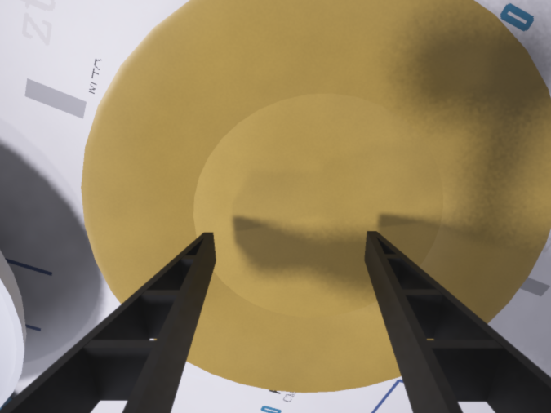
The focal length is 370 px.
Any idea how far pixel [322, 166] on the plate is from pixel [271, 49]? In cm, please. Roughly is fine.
Roughly 5 cm

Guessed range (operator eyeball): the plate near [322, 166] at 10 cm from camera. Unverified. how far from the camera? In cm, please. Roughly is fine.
Roughly 16 cm

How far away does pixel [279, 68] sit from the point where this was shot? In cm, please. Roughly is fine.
Roughly 13 cm

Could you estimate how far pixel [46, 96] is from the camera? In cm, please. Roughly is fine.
Roughly 15 cm

